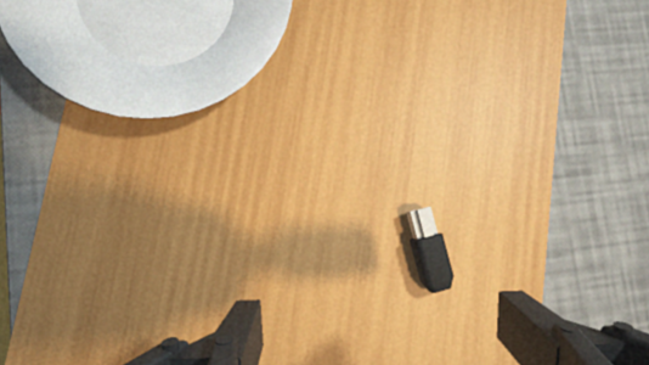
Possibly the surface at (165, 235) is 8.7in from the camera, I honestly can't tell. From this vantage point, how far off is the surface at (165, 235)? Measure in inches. around 7.8in
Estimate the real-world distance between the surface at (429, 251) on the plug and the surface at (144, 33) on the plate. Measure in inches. around 7.4in
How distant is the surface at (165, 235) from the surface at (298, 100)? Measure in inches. around 3.9in
